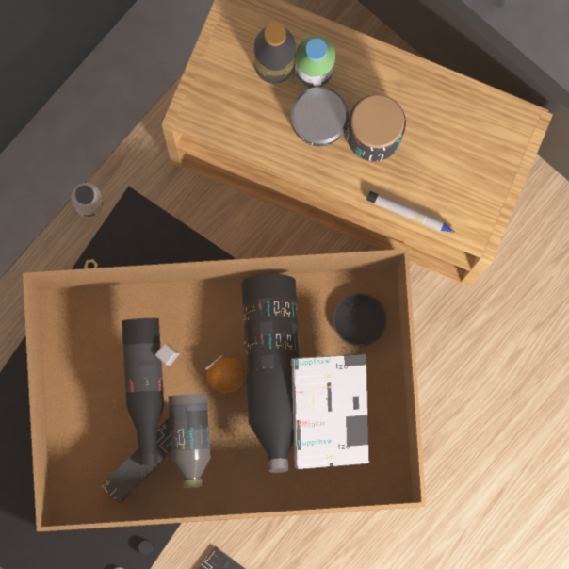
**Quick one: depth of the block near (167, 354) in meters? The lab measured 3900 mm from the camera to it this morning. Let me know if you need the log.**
3.9 metres

